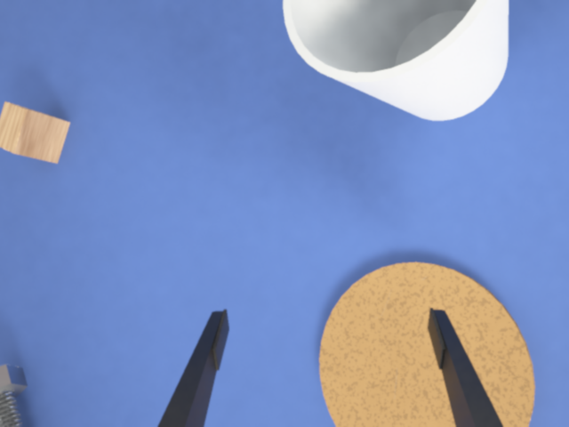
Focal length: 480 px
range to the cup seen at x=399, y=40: 21.6 centimeters.
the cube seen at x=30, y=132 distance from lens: 34.4 centimeters.
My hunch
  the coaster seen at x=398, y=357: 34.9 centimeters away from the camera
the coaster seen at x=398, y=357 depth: 20 centimeters.
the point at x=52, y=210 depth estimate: 36.1 centimeters.
